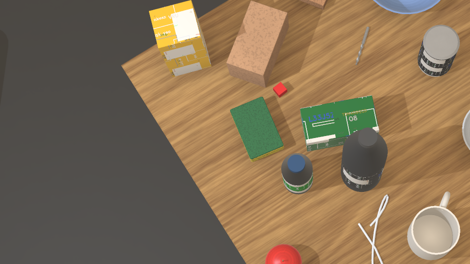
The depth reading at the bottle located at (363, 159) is 1.8 m.
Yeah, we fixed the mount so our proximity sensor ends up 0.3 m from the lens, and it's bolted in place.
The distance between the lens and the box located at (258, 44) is 2 m.
